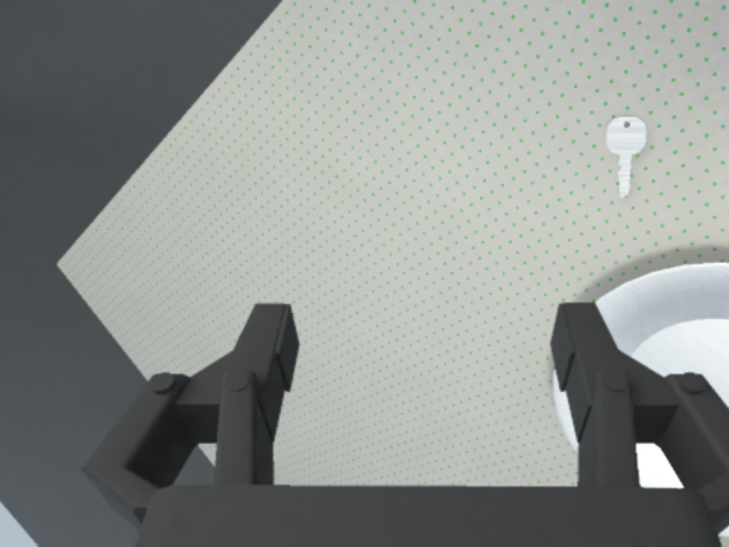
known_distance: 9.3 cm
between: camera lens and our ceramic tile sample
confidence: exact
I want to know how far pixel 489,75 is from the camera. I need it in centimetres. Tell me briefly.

39 cm.

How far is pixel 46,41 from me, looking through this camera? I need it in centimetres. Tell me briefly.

Somewhere near 192.6 cm.

